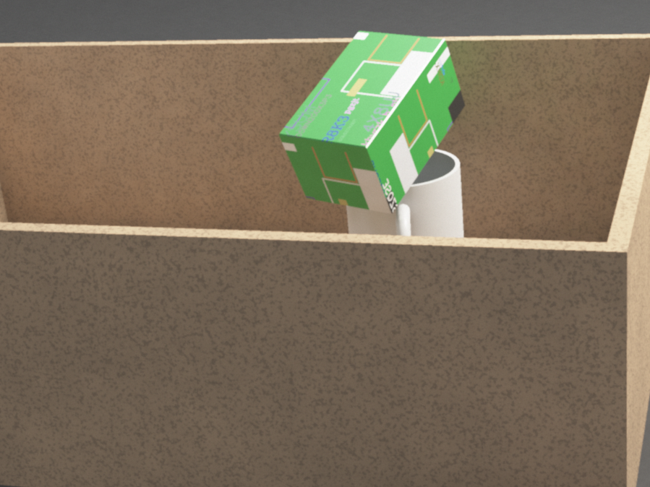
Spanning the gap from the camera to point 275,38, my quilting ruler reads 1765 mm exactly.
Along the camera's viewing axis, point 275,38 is 1765 mm out.
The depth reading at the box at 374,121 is 880 mm.
